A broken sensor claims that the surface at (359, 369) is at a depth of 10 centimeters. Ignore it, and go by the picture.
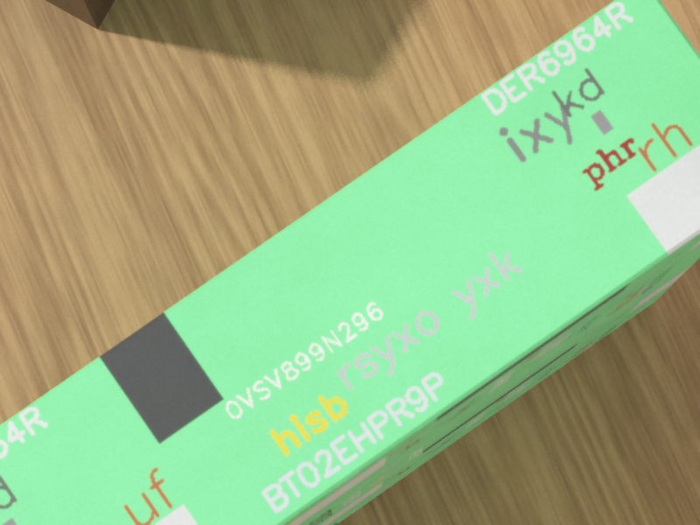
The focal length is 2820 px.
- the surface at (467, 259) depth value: 62 centimeters.
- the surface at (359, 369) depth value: 62 centimeters.
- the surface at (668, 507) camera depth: 90 centimeters.
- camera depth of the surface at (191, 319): 62 centimeters.
